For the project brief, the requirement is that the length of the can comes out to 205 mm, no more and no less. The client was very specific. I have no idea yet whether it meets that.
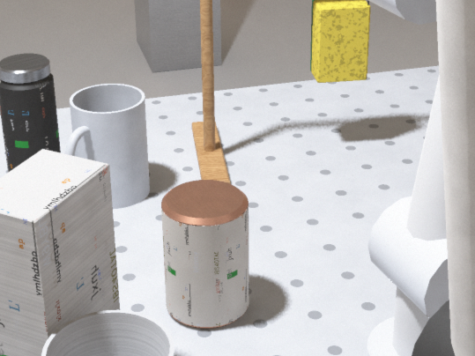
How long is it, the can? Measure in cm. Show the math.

Depth: about 80.2 cm
Edge pixels: (204, 180), (206, 328)
Size in the image = sqrt((206 - 204)^2 + (328 - 180)^2) = 148 px
Focal length: about 930 px
Physical size = depth * size in the image / focal length = 80.2 * 148 / 930 = 12.8 cm
